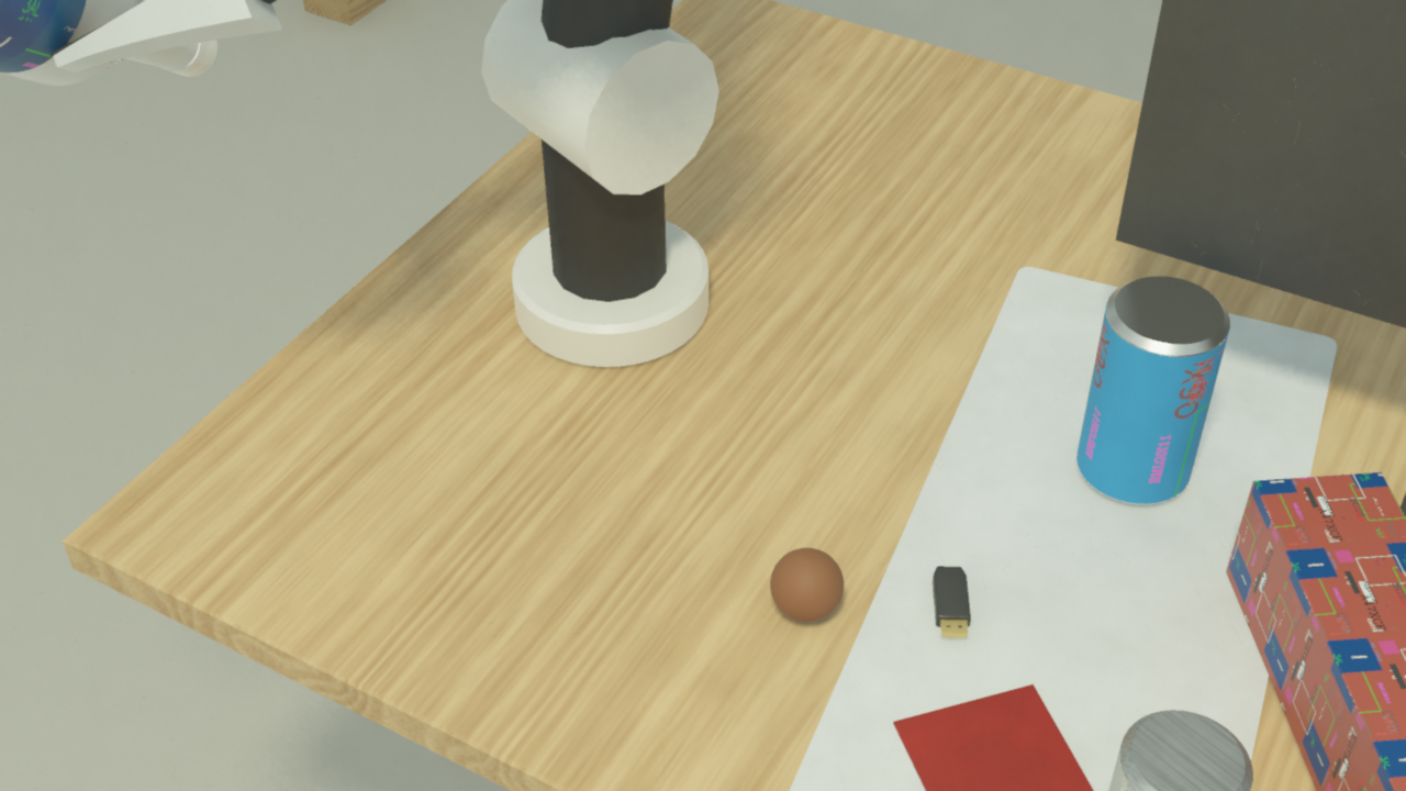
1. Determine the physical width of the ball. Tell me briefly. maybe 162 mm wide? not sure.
About 38 mm.
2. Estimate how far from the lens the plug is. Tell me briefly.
908 mm, roughly.
